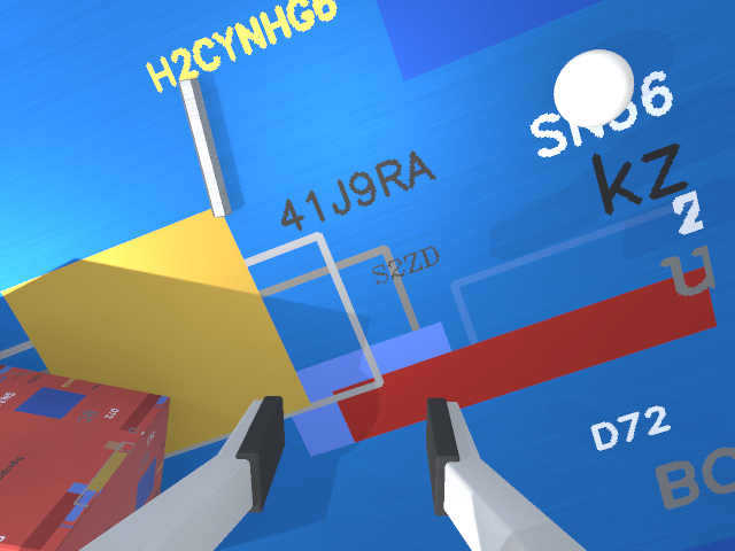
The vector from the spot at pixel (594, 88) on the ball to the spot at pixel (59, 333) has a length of 25.2 centimeters.
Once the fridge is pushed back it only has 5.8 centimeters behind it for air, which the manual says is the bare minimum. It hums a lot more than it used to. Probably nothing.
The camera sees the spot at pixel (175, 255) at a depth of 23.4 centimeters.
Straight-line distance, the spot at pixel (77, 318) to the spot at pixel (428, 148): 17.9 centimeters.
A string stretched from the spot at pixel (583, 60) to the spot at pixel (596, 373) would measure 14 centimeters.
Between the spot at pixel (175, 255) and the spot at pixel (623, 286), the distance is 20.1 centimeters.
